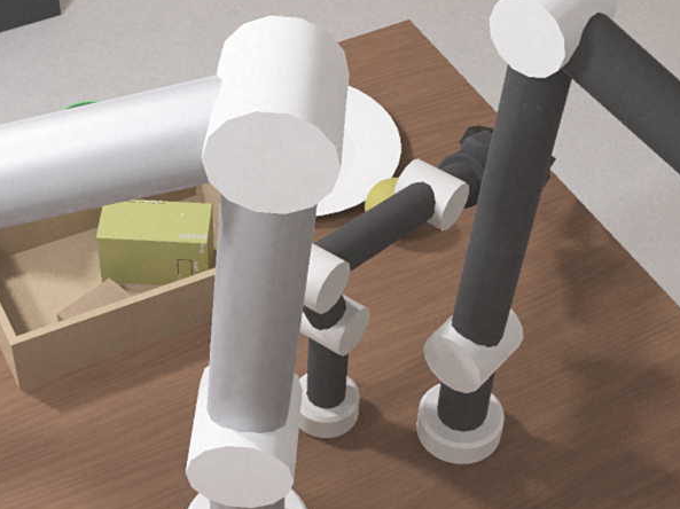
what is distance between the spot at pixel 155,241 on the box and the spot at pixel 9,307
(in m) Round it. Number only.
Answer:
0.2
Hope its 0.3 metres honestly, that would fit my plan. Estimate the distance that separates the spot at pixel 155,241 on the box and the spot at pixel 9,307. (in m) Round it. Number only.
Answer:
0.2
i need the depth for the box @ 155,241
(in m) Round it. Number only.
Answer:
1.6
